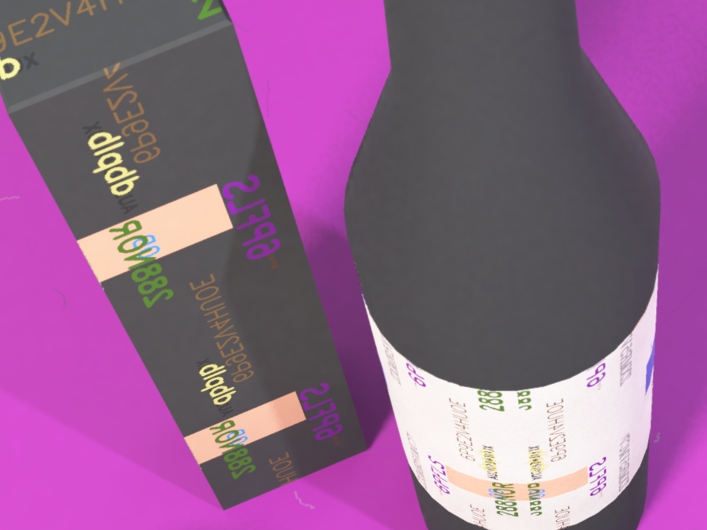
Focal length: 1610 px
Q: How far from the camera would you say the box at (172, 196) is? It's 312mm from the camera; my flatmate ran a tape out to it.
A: 312mm.
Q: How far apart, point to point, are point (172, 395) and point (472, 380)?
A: ~91mm.
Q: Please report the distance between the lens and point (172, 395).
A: ~372mm.
